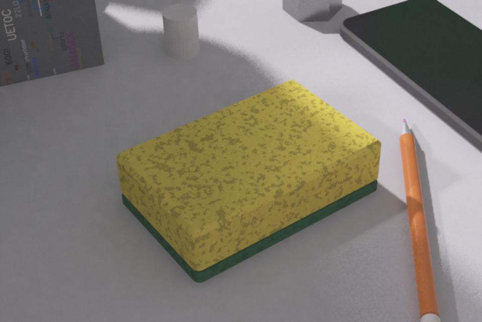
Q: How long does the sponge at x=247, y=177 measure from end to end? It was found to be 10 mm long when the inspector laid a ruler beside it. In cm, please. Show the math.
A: 10 mm can't be right, so I'll go by the picture.
Distance: about 38.0 cm
Edges: (144, 226), (348, 118)
Span in pixels = sqrt((348 - 144)^2 + (226 - 118)^2) = 231 px
Focal length: about 850 px
Actual span = distance * span in pixels / focal length = 38.0 * 231 / 850 = 10.3 cm
